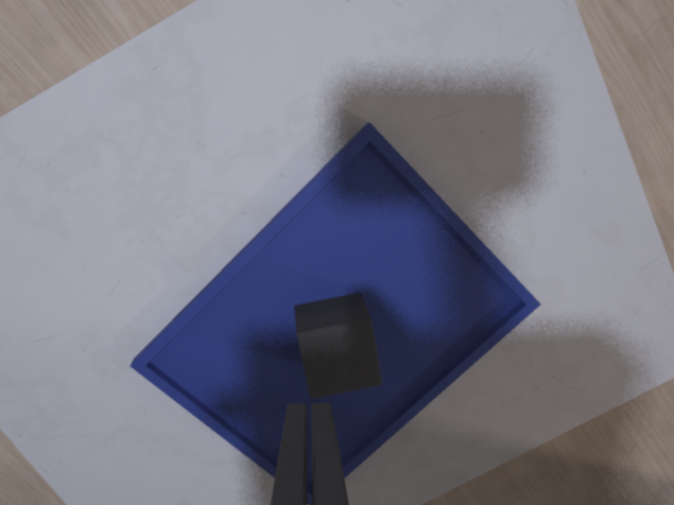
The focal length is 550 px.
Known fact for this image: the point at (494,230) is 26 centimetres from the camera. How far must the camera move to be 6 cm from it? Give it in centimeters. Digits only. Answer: 20
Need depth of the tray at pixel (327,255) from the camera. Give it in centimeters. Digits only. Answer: 25.2
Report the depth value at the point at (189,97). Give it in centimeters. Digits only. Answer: 22.9
